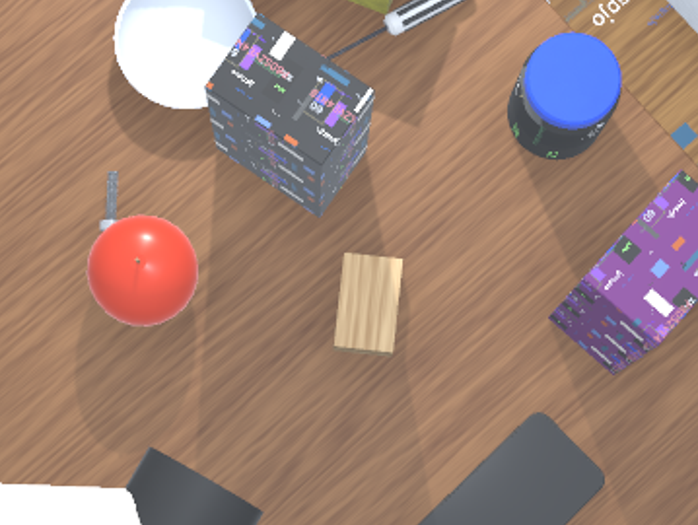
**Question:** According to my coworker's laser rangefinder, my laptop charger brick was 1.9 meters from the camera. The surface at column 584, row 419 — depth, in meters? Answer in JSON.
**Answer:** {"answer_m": 1.35}

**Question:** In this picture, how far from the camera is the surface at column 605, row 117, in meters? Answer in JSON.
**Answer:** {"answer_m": 1.31}

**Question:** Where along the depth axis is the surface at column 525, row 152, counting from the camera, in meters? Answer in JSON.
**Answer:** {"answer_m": 1.39}

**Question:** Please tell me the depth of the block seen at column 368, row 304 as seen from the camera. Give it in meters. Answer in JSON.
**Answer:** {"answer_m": 1.34}

